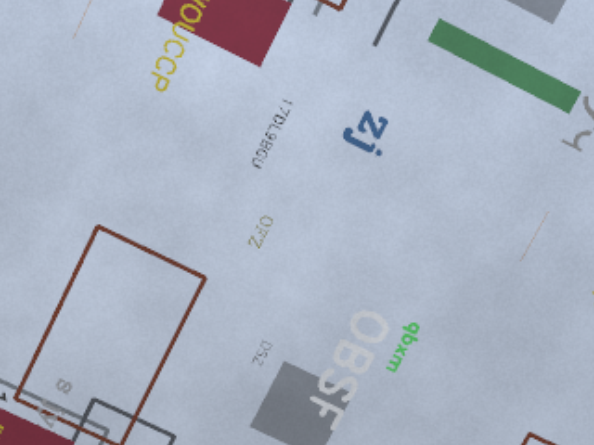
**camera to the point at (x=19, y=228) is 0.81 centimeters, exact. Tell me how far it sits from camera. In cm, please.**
Roughly 20.2 centimeters. The 0.81 centimeters figure must have the wrong number or unit.

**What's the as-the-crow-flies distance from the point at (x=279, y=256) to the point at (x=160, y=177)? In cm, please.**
3.8 centimeters

